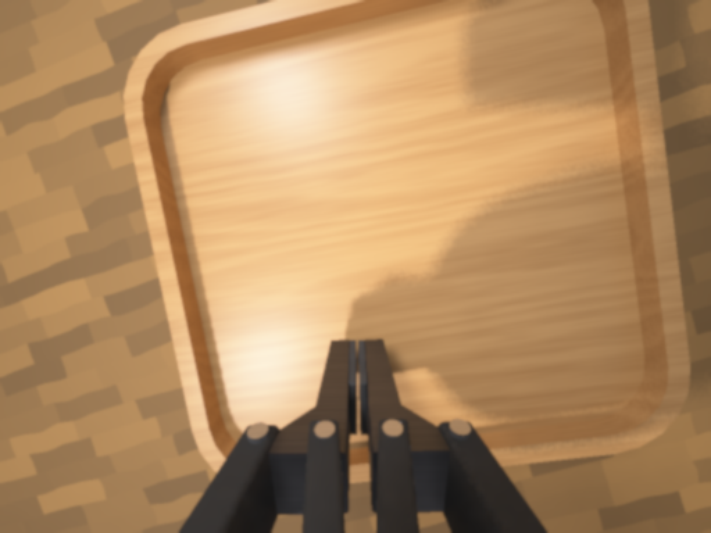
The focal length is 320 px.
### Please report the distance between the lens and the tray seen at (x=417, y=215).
~11.8 cm.

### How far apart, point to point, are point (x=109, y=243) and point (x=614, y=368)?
~20.2 cm.

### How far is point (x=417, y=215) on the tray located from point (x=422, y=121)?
~3.4 cm.

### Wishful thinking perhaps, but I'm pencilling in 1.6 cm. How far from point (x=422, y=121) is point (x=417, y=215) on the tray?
~3.4 cm.

